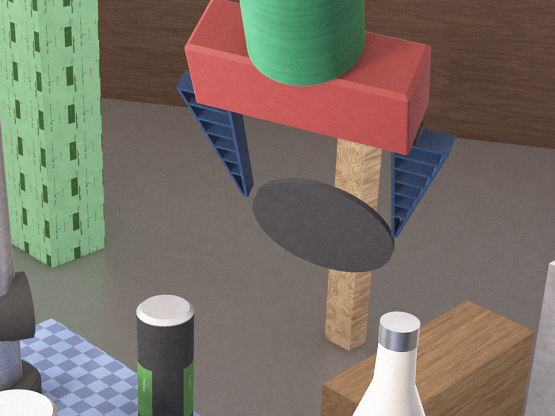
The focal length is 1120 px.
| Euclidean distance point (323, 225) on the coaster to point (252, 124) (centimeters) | 348.5 |
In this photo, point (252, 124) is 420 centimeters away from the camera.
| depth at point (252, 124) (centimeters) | 420 |
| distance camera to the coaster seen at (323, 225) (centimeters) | 75.9 |
